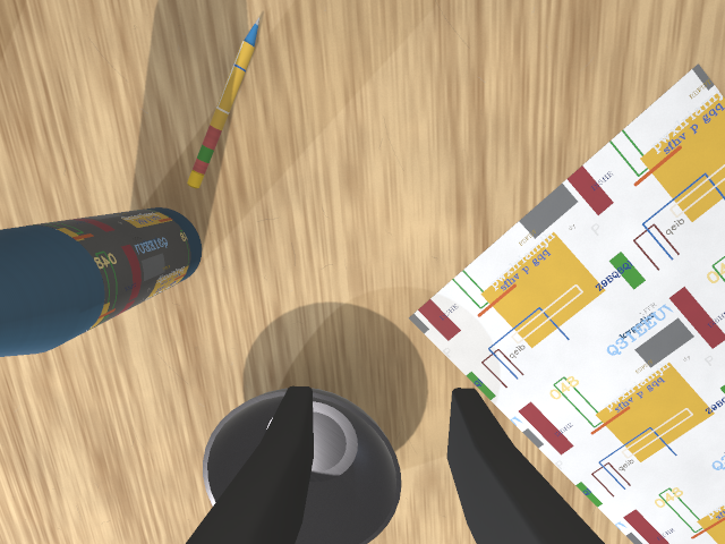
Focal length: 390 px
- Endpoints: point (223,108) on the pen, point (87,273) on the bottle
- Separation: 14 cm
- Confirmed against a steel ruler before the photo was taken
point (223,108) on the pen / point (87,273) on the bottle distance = 14 cm
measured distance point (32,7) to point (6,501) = 42 cm
